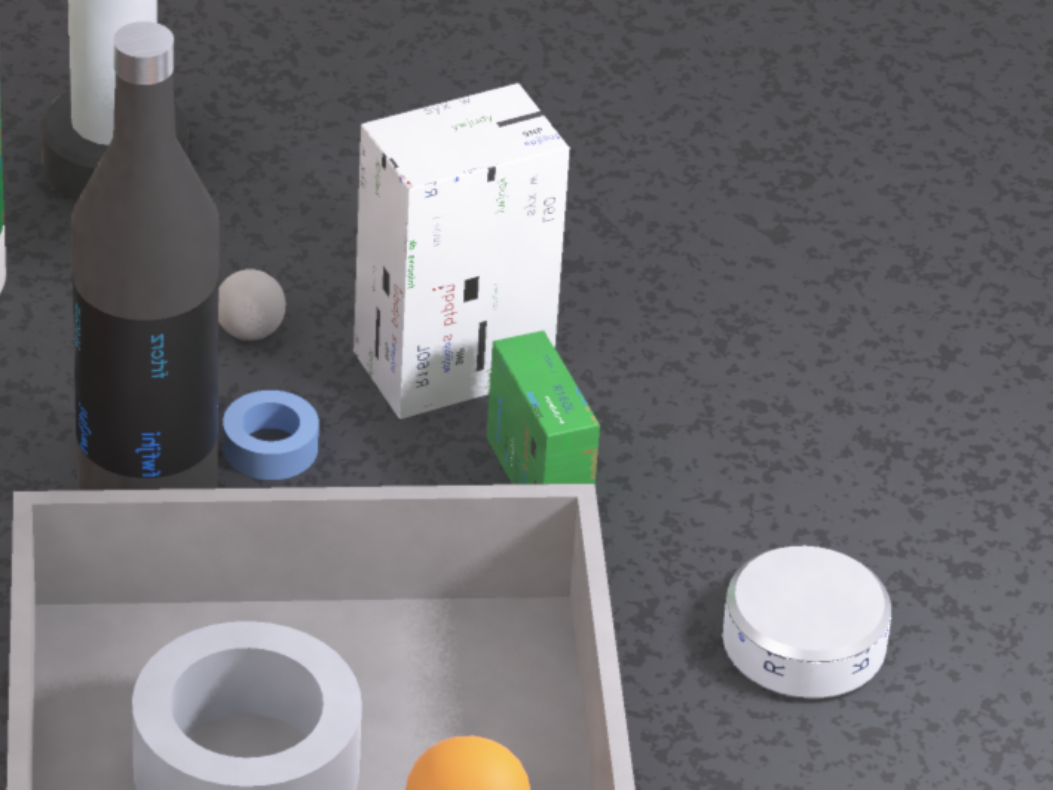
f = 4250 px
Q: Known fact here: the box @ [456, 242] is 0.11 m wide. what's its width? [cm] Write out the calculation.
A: Physical span ≈ 11.0 cm (given)
No estimate is needed, so the answer is 11.0 cm.
